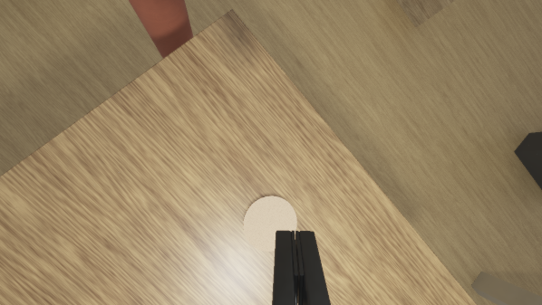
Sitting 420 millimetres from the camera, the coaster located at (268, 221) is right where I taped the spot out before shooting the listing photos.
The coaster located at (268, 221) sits 420 millimetres from the camera.
